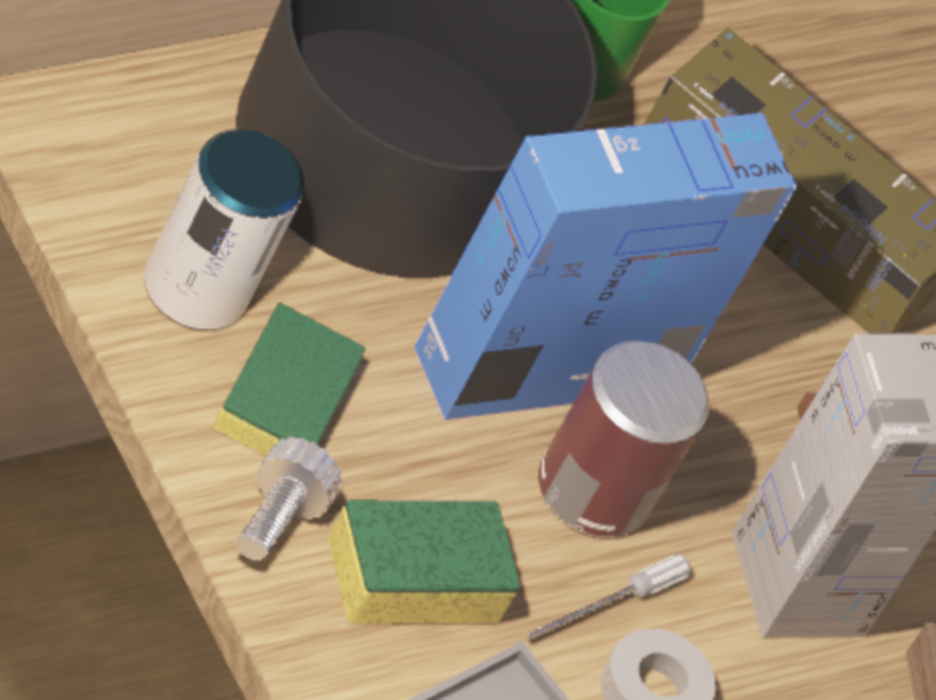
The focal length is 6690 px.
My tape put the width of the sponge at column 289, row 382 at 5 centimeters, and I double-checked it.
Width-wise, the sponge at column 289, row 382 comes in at 5 centimeters.
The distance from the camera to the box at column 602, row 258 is 327 centimeters.
